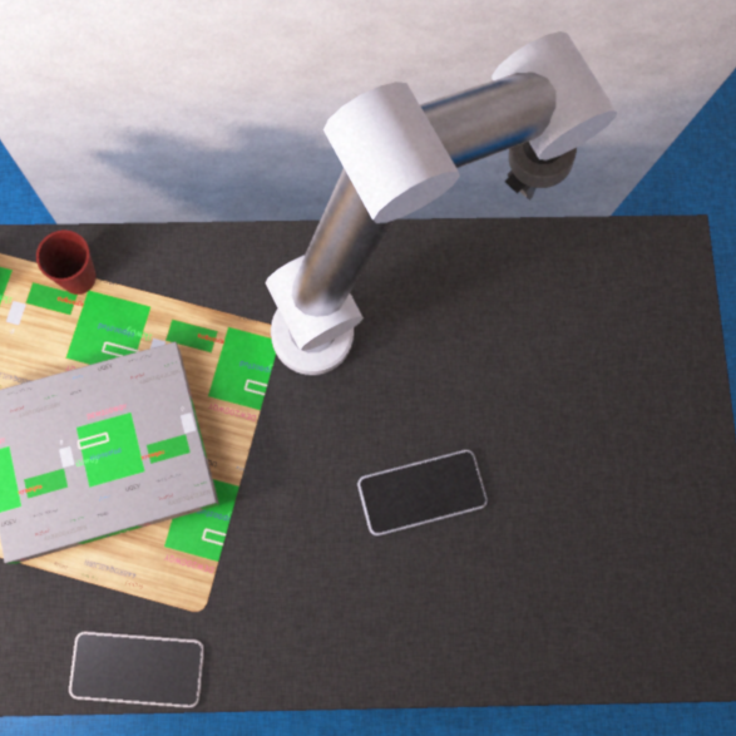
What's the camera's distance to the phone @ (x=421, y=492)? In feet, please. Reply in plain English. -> Roughly 4.9 feet.
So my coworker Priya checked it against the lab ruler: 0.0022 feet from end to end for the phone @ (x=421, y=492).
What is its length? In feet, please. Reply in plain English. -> Roughly 0.5 feet. The 0.0022 feet figure must have the wrong number or unit.
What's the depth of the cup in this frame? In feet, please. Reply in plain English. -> Close to 5.1 feet.
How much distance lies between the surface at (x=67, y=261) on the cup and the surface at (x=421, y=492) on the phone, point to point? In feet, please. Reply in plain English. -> Approximately 1.8 feet.
